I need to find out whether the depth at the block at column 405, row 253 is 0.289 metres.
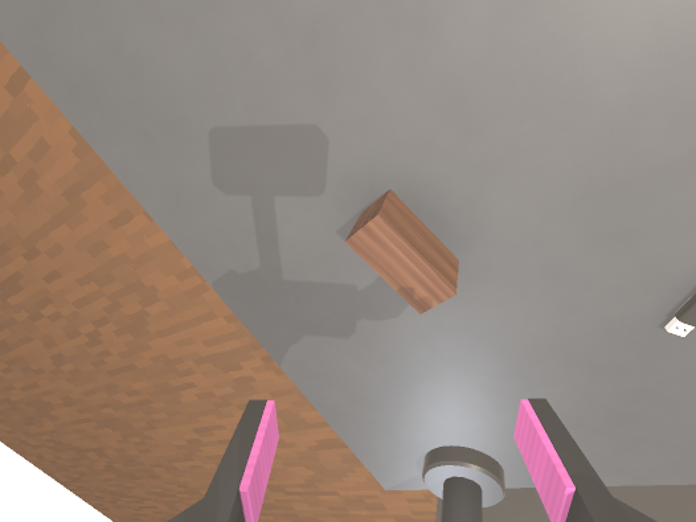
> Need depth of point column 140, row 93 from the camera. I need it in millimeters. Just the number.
281
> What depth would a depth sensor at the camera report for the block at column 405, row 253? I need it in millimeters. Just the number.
242
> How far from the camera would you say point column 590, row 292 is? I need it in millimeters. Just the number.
264
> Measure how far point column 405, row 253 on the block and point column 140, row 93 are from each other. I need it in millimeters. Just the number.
227
